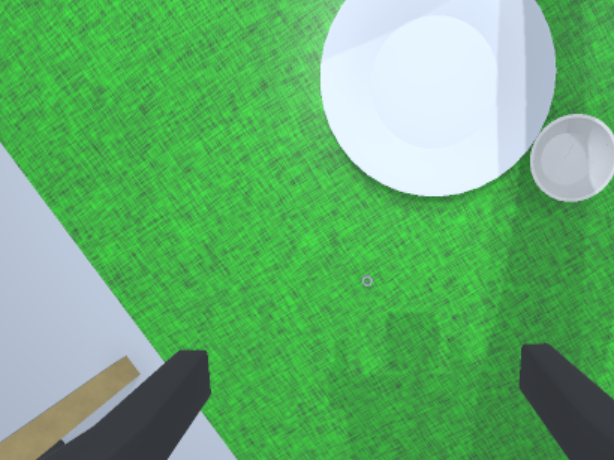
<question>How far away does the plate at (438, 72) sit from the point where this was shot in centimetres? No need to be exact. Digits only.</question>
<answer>30</answer>
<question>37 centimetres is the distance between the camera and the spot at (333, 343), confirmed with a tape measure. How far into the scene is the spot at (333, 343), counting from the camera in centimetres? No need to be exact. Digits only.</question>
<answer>37</answer>
